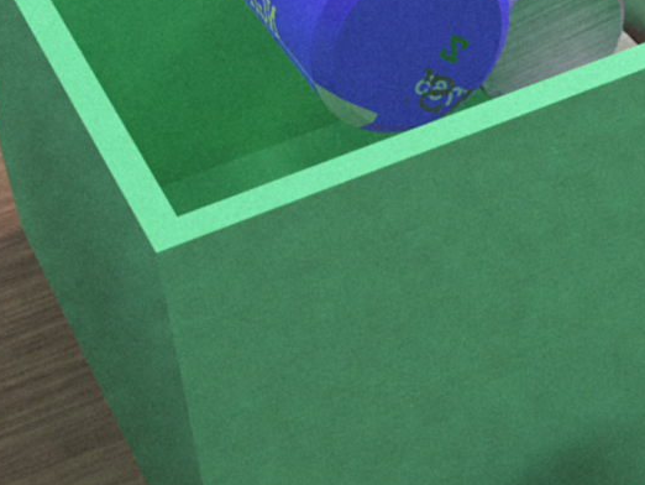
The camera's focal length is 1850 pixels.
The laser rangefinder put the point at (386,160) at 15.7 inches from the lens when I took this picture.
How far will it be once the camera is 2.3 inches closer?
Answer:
13.4 inches.
